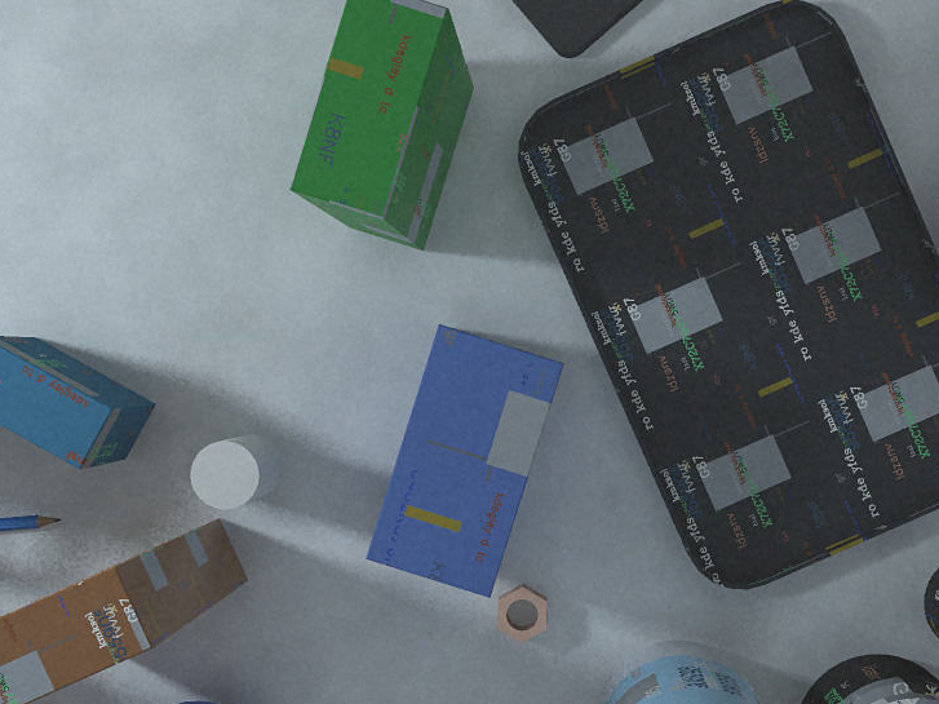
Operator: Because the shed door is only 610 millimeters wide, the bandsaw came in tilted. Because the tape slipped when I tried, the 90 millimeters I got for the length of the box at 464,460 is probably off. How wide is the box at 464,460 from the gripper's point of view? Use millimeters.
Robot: 62 millimeters
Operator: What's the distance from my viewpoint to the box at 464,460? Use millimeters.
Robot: 719 millimeters
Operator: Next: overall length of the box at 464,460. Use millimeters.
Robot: 118 millimeters
